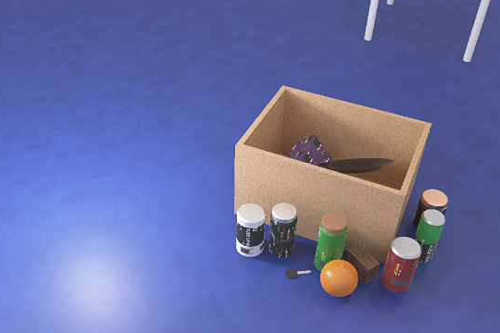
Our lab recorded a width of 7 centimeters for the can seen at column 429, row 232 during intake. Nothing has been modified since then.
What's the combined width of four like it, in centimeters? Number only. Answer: 28
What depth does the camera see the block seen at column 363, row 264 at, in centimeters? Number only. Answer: 168
